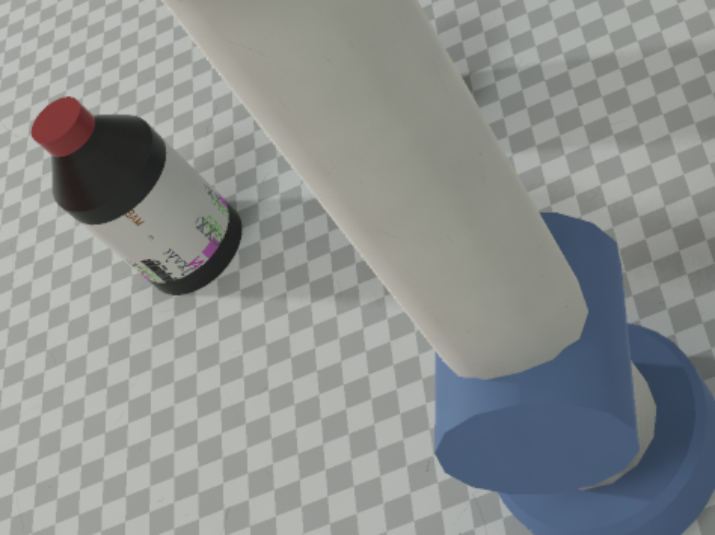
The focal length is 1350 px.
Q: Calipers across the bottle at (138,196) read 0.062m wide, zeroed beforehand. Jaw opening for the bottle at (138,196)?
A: 0.062m
